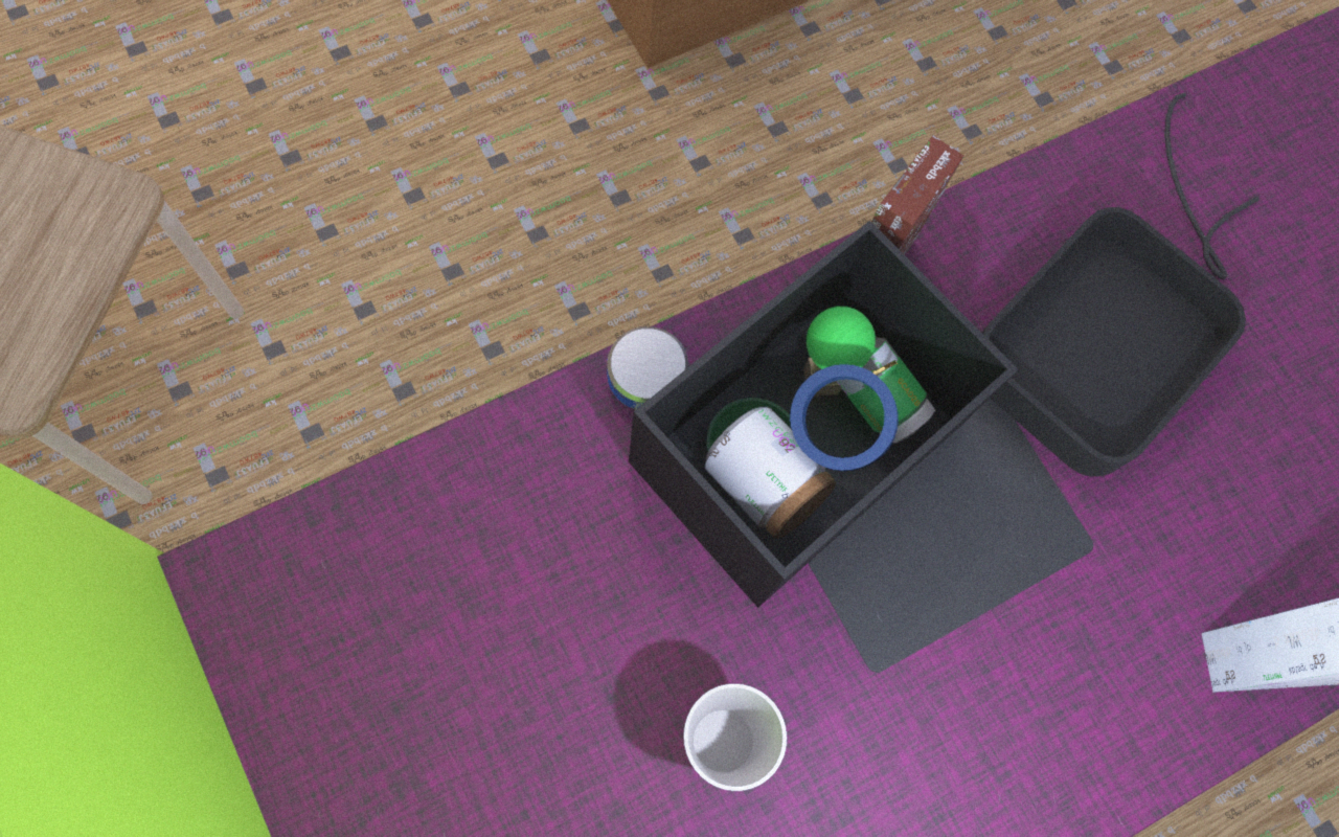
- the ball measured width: 2.5 inches
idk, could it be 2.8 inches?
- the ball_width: 2.5 inches
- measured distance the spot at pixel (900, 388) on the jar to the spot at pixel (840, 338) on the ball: 3.9 inches
